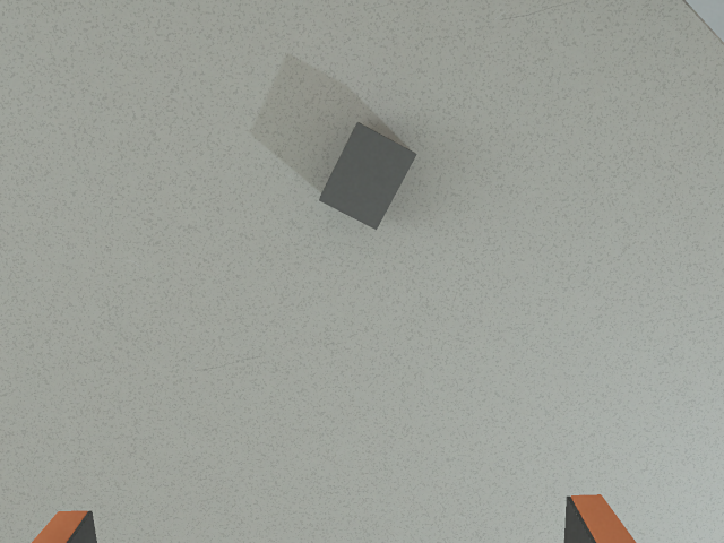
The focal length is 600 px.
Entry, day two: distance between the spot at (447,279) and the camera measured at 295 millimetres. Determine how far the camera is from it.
295 millimetres
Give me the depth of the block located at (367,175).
Roughly 258 millimetres
